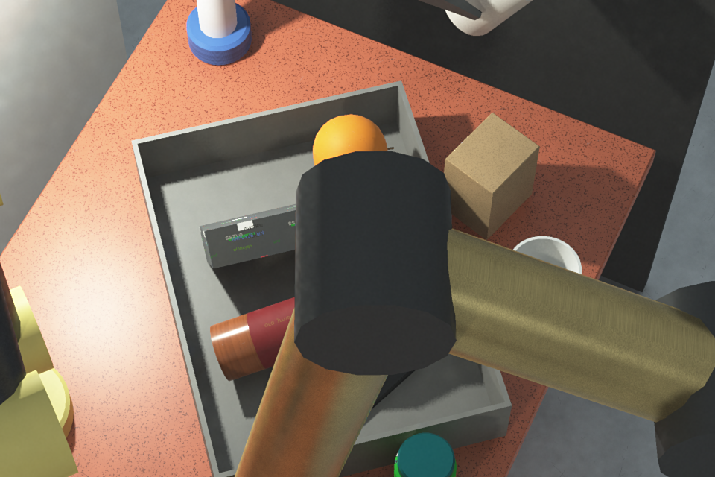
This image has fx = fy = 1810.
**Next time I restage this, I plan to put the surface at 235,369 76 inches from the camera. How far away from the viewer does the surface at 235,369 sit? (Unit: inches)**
72.2

